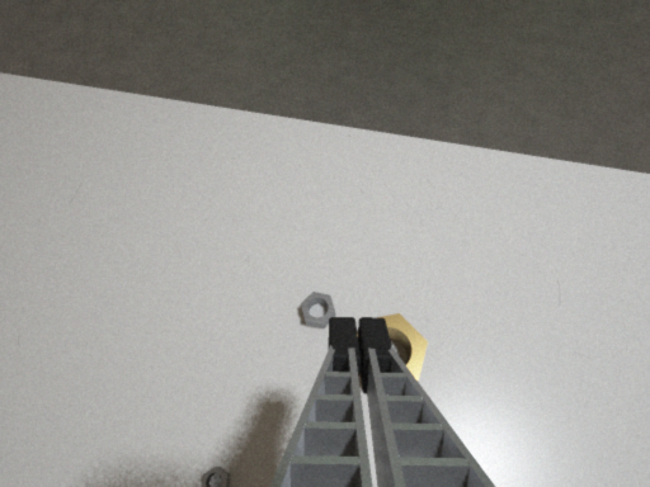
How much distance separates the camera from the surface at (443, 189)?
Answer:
Roughly 31 centimeters
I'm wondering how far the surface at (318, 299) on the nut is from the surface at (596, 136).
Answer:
Roughly 116 centimeters
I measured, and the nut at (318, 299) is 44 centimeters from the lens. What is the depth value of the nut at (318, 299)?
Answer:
44 centimeters
